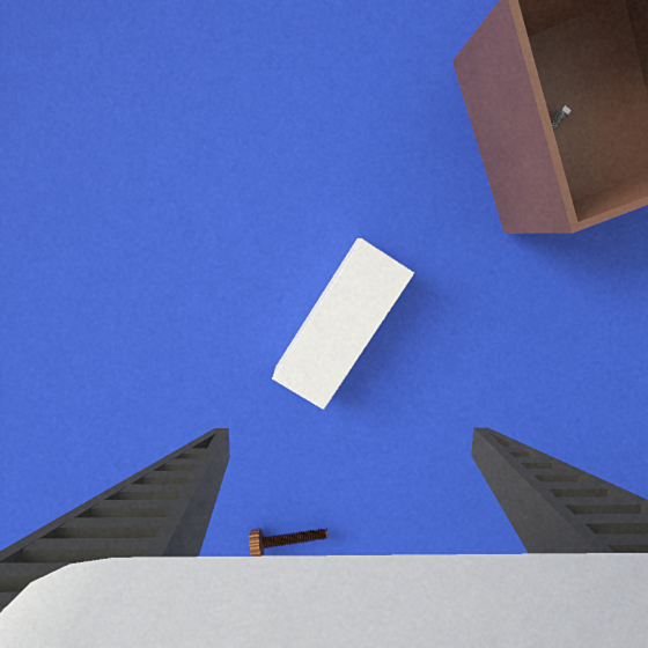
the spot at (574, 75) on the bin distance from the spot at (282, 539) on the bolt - 0.346 metres
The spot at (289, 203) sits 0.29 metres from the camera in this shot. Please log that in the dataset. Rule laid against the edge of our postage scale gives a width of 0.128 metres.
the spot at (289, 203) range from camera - 0.29 metres
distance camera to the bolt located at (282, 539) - 0.32 metres
